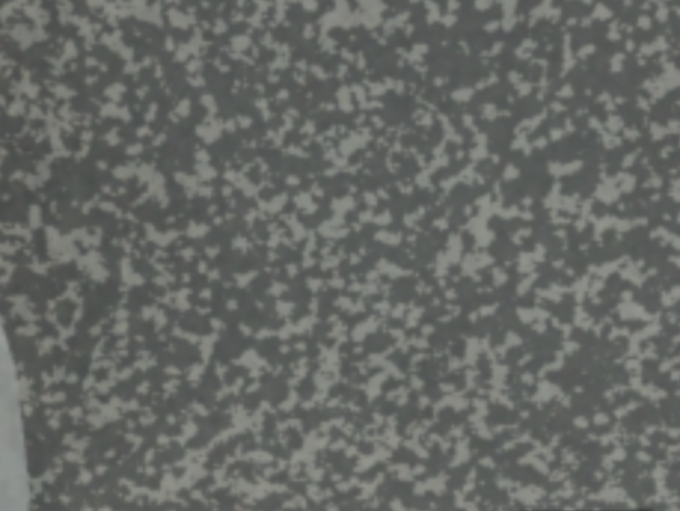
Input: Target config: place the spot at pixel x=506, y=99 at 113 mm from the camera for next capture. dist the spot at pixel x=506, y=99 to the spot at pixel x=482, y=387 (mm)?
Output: 29
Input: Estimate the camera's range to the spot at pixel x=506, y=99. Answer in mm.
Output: 145
